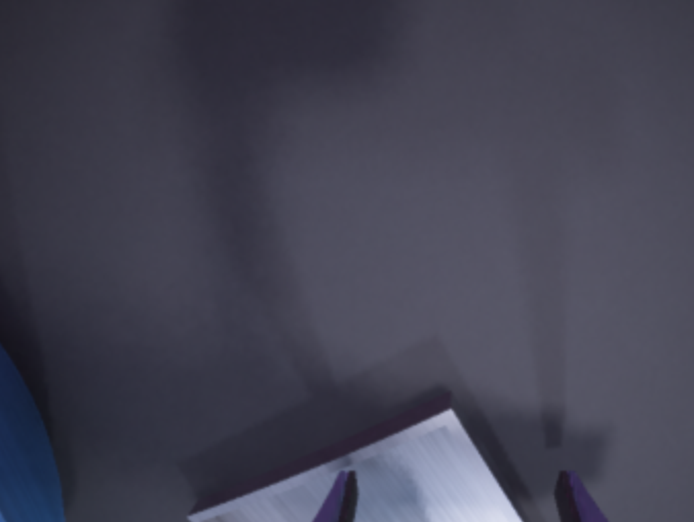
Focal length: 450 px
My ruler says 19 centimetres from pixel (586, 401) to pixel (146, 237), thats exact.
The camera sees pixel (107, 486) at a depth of 22 centimetres.
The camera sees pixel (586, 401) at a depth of 15 centimetres.
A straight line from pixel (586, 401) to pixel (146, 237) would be 19 centimetres long.
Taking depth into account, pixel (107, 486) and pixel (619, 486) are 28 centimetres apart.
